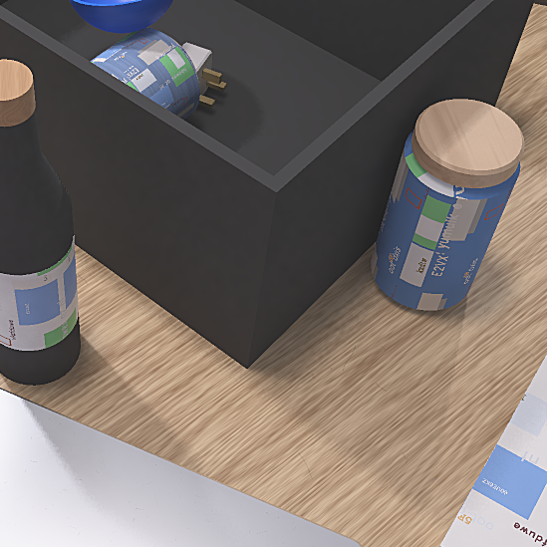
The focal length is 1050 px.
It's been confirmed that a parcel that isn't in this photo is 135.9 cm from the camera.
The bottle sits 56.2 cm from the camera.
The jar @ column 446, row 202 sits 62.8 cm from the camera.
